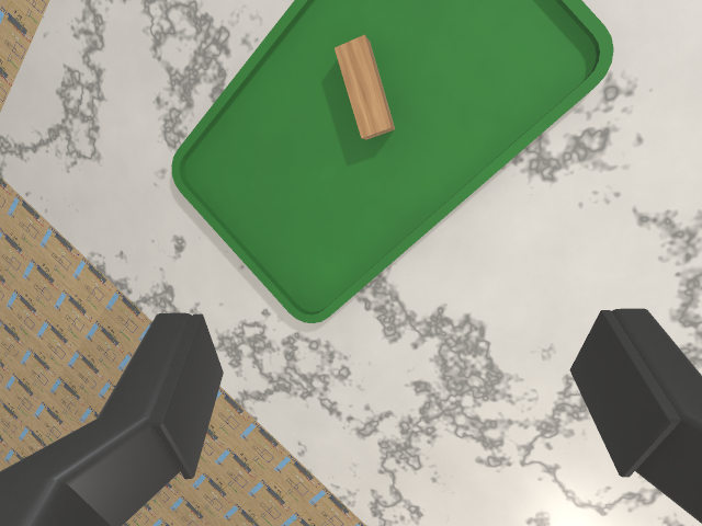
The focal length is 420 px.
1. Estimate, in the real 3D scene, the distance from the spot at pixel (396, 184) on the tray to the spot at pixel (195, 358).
My estimate is 263mm.
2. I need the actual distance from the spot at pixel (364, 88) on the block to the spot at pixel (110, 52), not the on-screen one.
approx 241mm
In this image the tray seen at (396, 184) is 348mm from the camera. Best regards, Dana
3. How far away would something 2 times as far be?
That would be 696mm.
